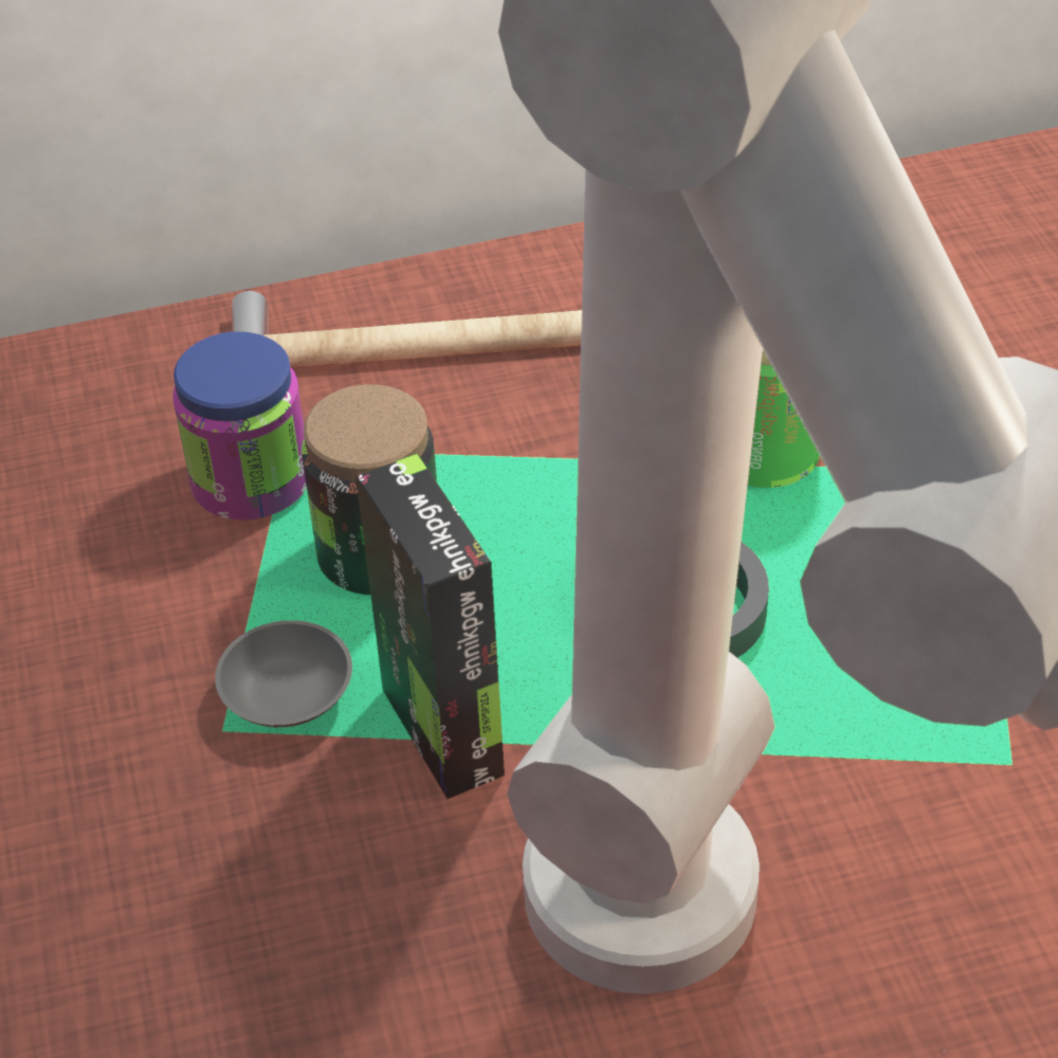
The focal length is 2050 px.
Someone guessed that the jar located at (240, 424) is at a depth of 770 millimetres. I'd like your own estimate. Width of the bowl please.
Around 83 millimetres
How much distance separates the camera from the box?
Around 1092 millimetres
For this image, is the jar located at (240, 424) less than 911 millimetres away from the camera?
No
